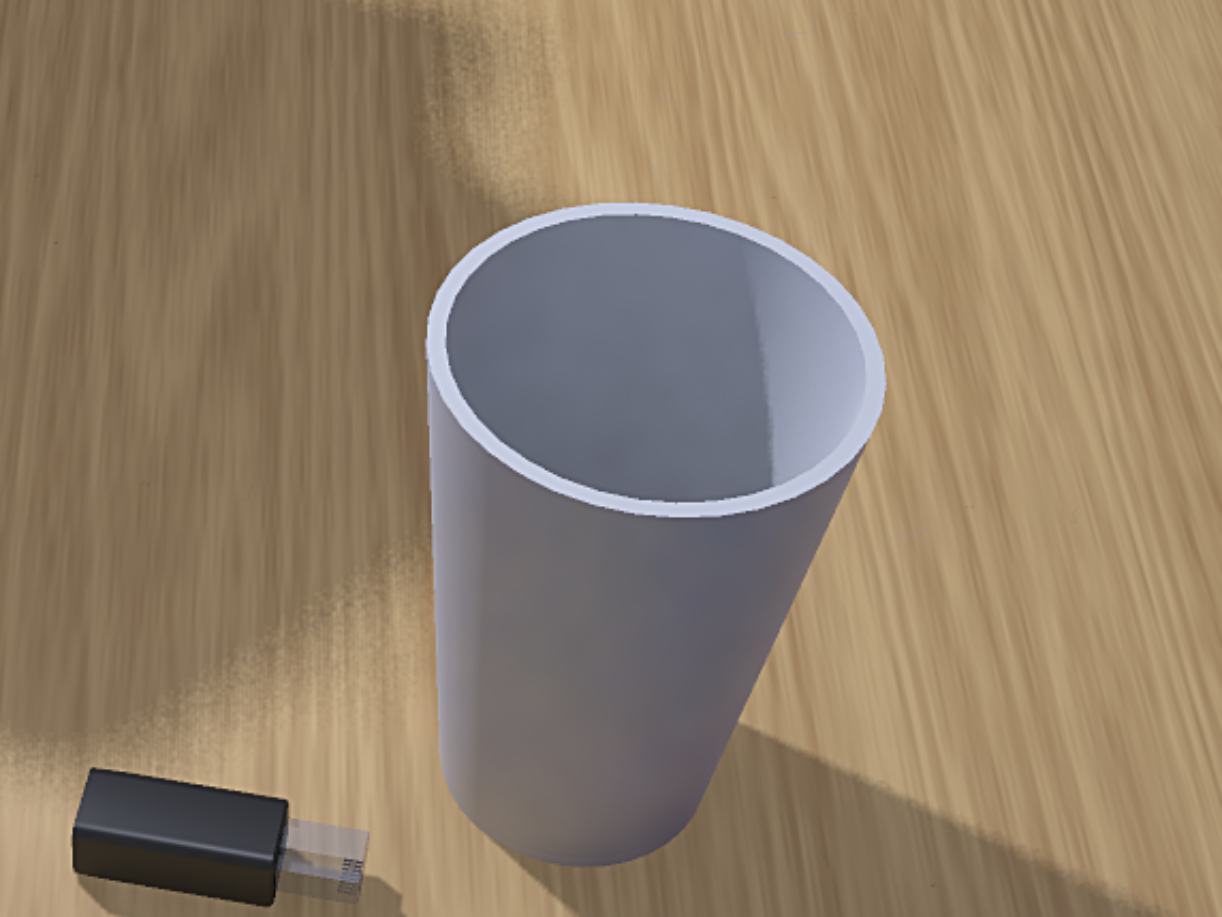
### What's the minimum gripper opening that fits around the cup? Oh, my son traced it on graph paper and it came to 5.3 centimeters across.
5.3 centimeters

